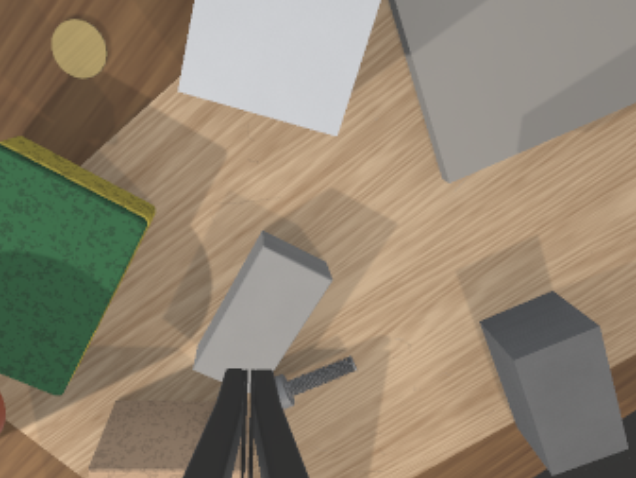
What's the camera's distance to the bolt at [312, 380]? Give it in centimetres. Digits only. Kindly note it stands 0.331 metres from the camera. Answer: 33.1
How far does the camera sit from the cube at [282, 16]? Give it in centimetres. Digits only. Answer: 19.9
